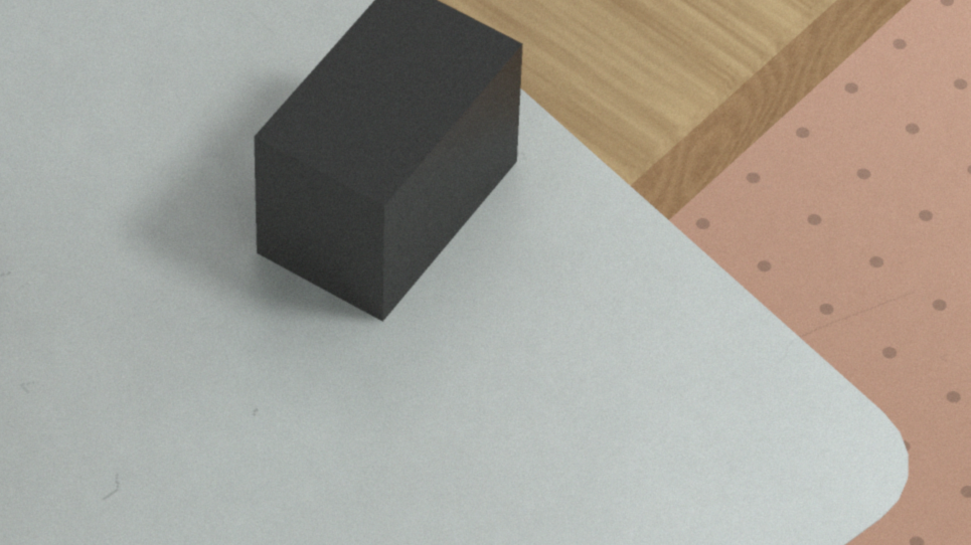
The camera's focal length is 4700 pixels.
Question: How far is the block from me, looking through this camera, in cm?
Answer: 92.1

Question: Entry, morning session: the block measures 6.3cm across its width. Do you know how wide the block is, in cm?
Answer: 6.3

